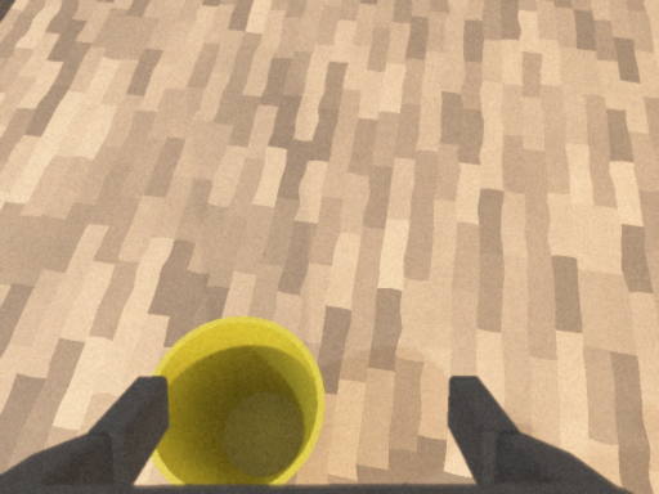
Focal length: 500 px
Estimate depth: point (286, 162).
approx. 39.8 cm

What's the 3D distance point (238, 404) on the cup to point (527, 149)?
approx. 29.4 cm

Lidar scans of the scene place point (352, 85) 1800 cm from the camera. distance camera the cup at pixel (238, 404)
approx. 30.7 cm

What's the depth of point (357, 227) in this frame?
approx. 37 cm

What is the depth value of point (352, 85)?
It looks closer to 43.7 cm, so I'd double-check that 1800 cm.

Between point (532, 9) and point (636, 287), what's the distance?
approx. 29.2 cm

